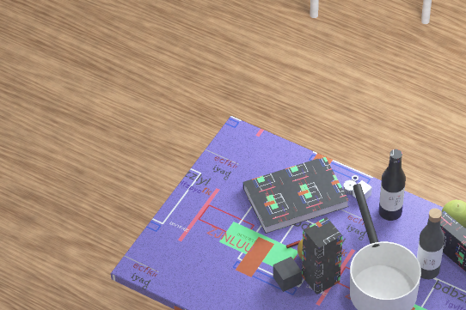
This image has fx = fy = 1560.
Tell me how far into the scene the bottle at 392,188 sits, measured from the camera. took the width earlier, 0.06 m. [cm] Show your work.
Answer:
Physical span ≈ 6.0 cm (from the question)
Edges: (381, 183), (404, 186)
Span in the image = √((404 − 381)² + (186 − 183)²) = 23 px
Depth = focal length × physical span / span in the image = 1560 × 6.0 / 23 = 407.0 cm
